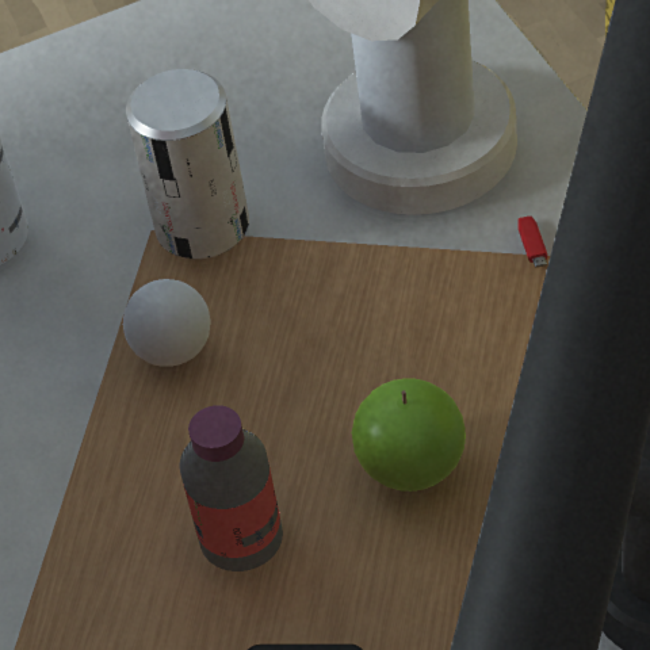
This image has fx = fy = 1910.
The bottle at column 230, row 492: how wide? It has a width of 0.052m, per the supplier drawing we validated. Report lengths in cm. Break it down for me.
Real size = 5.2 cm (given)
No estimate is needed, so the answer is 5.2 cm.
